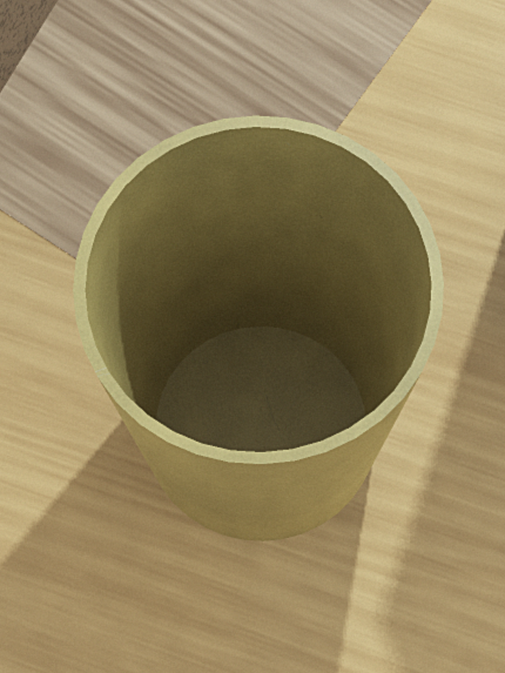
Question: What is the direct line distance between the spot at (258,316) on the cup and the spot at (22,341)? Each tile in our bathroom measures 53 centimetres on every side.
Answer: 6.7 centimetres.

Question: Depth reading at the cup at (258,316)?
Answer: 98.7 centimetres.

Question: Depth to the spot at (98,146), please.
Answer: 101.5 centimetres.

